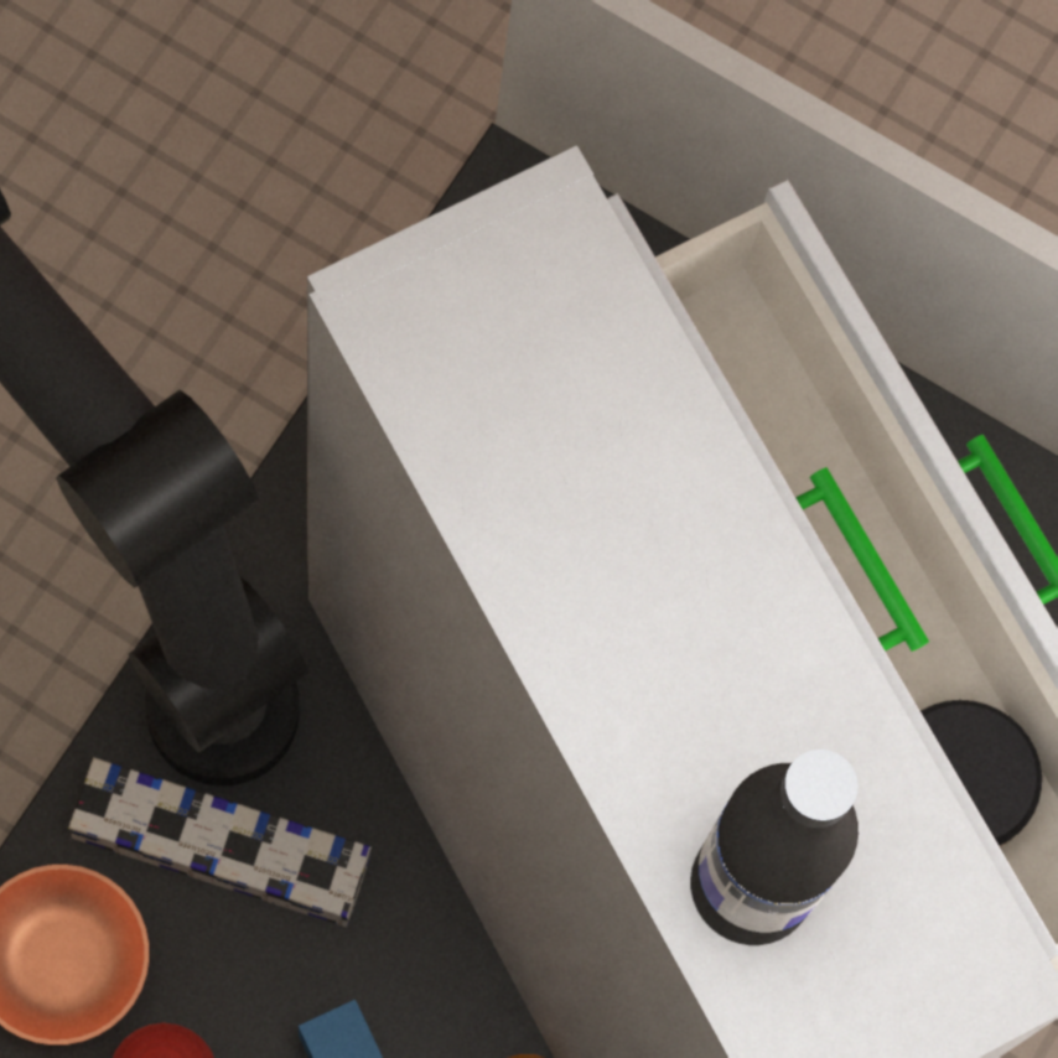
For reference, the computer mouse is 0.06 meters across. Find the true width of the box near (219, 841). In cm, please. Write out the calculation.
Depth ≈ 221.4 cm
Edges: (206, 882), (232, 803)
Size in pixels = √((232 − 206)² + (882 − 803)²) = 83 px
Focal length ≈ 3390 px
Actual size = depth × size in pixels / focal length = 221.4 × 83 / 3390 = 5.4 cm
